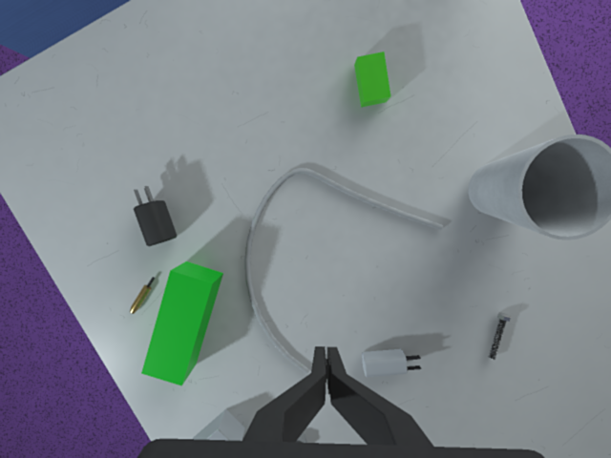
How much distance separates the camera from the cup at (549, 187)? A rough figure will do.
34 cm
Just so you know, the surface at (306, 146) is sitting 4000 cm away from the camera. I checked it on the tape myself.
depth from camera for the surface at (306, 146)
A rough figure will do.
About 38 cm, going by the photo. Is 4000 cm a typo?
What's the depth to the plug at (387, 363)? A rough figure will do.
38 cm
